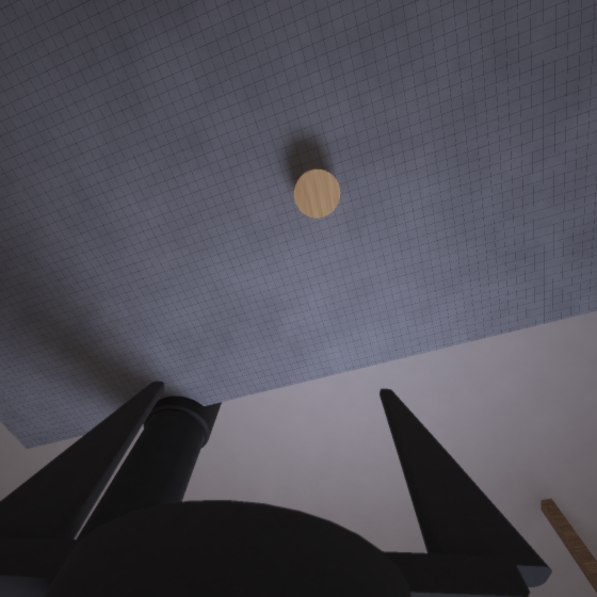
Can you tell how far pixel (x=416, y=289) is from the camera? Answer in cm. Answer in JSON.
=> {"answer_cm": 33.8}
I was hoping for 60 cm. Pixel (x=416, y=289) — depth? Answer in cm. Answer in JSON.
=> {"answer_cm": 33.8}
